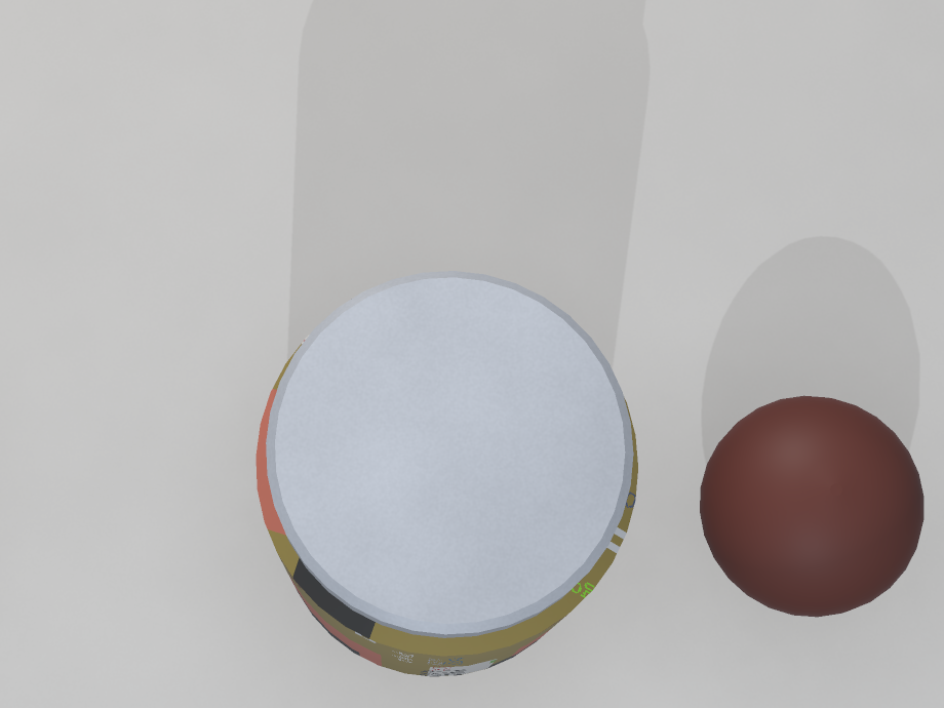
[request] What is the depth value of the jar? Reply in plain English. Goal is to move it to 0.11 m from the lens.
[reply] The camera is 0.391 m from the jar.
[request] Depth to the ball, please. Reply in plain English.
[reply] About 0.455 m.
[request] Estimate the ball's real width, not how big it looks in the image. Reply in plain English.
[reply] Probably around 0.055 m.
